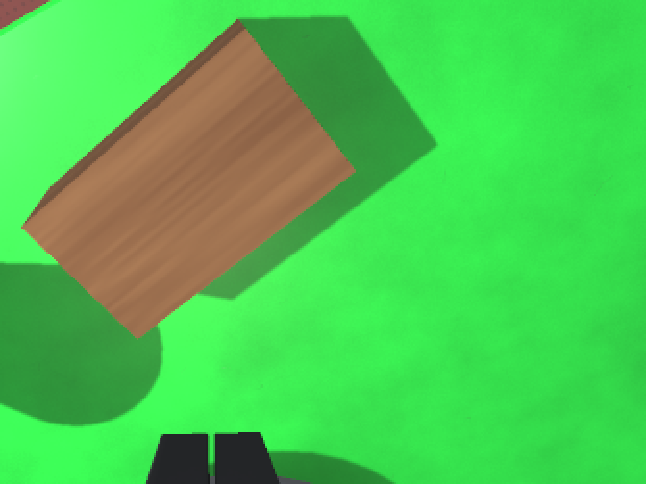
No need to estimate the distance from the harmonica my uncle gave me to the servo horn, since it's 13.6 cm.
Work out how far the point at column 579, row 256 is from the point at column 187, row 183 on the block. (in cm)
approx 18.8 cm
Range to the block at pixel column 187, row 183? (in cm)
22.6 cm or so.
